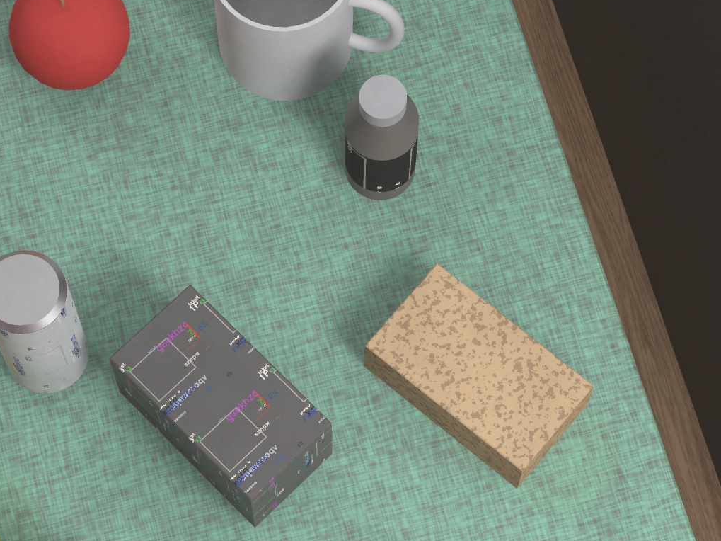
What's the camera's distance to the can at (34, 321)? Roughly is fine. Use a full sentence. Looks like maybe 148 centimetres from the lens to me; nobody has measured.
The range from the camera to the can at (34, 321) is 138 centimetres.
